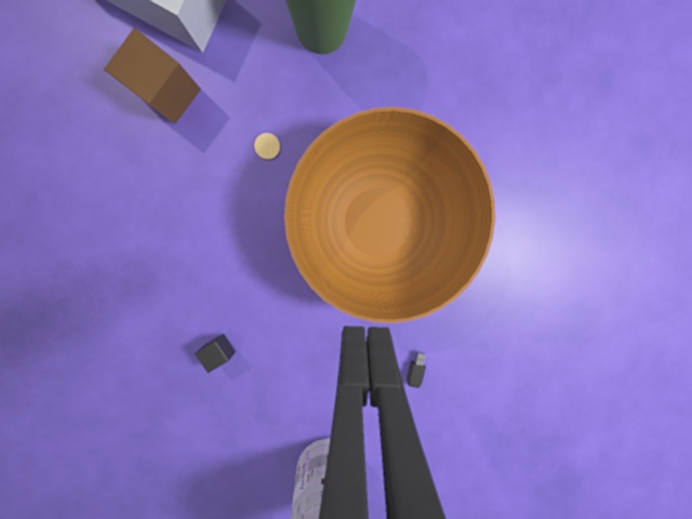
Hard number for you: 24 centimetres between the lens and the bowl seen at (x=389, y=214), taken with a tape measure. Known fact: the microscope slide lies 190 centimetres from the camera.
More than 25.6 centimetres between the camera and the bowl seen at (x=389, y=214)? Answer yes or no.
no

